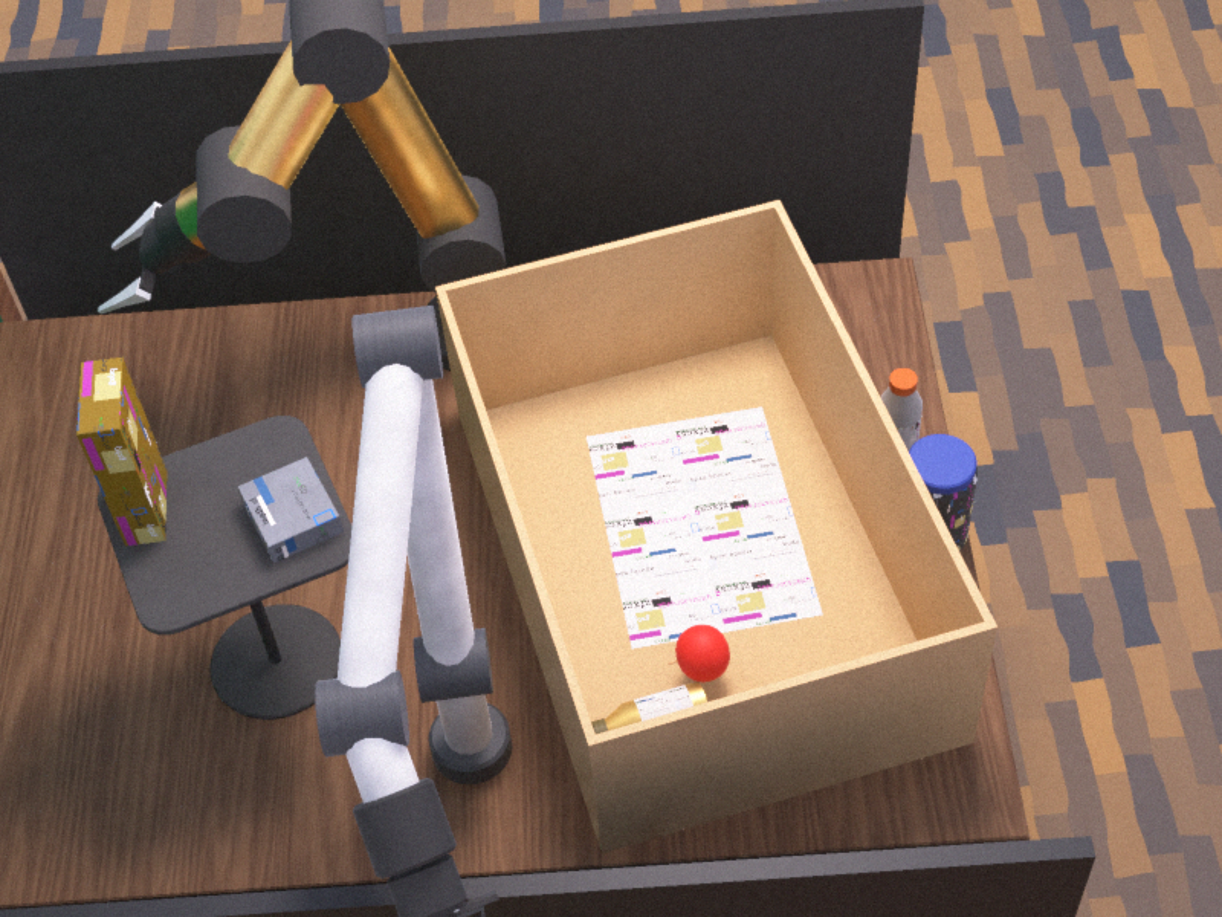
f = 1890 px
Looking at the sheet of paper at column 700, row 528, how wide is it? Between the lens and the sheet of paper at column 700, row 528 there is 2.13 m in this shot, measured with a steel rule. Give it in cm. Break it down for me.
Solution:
Distance ≈ 213.0 cm (from the question)
Edges: (609, 546), (790, 507)
Size in pixels = sqrt((790 - 609)^2 + (546 - 507)^2) = 185 px
Physical size = distance * size in pixels / focal length = 213.0 * 185 / 1890 = 20.8 cm
